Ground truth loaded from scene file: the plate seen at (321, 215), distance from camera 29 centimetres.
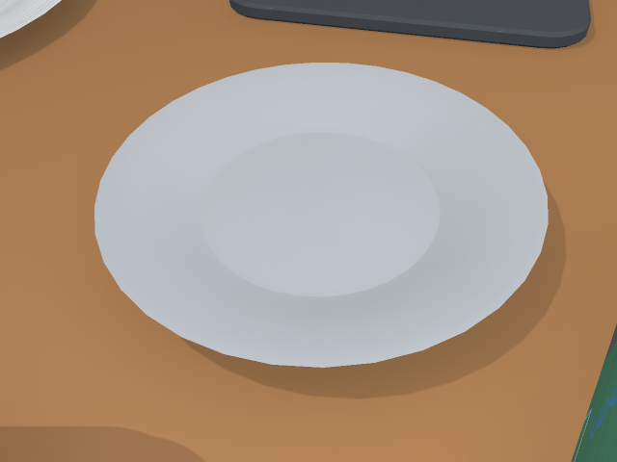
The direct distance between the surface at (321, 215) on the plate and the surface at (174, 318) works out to 9 centimetres.
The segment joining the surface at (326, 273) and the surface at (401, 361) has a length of 5 centimetres.
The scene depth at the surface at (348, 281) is 26 centimetres.
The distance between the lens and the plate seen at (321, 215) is 29 centimetres.
